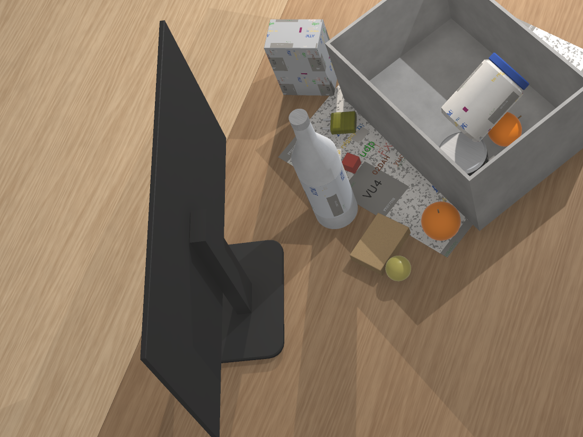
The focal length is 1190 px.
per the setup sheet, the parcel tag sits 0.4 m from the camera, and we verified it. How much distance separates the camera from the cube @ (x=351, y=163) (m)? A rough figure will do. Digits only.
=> 2.1
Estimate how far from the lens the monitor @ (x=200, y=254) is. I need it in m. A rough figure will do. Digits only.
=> 1.8
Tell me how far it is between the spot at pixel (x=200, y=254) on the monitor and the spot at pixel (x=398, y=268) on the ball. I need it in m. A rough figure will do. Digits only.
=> 0.3
